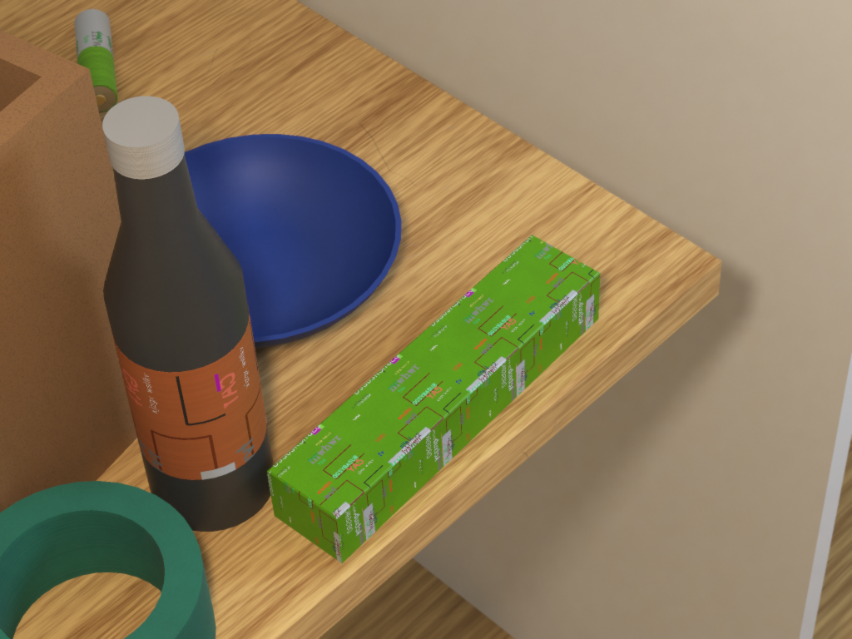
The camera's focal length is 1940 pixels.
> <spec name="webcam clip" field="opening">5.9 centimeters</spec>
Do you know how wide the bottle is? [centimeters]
Roughly 5.8 centimeters
